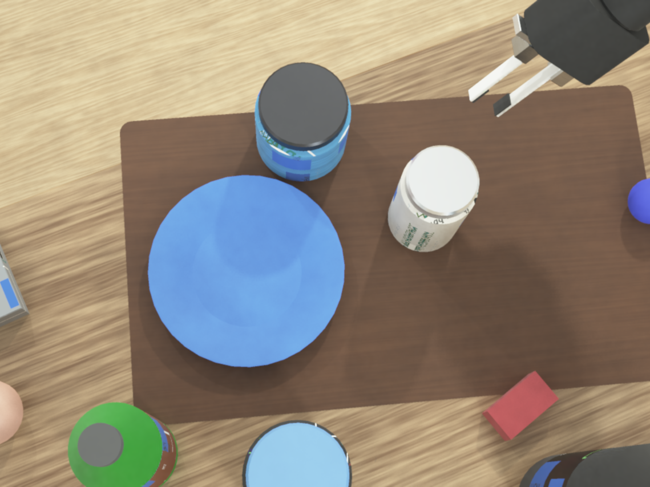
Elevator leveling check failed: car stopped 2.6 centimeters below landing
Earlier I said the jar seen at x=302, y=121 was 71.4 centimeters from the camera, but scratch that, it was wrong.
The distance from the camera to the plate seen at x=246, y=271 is 95.1 centimeters.
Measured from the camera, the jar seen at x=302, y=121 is 88.8 centimeters away.
